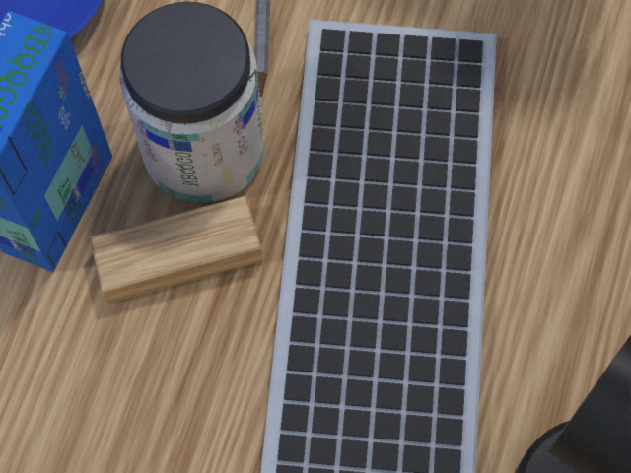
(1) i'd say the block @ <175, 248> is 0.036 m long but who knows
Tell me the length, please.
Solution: 0.103 m
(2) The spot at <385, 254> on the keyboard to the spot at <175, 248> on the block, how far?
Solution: 0.134 m
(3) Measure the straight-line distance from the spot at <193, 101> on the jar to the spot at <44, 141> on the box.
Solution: 0.09 m
